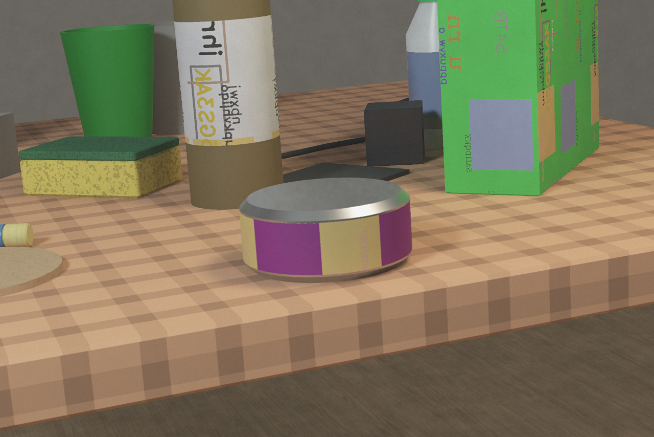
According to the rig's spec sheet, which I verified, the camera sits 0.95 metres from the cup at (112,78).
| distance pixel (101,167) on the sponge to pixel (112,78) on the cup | 0.19 metres |
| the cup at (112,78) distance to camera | 0.95 metres |
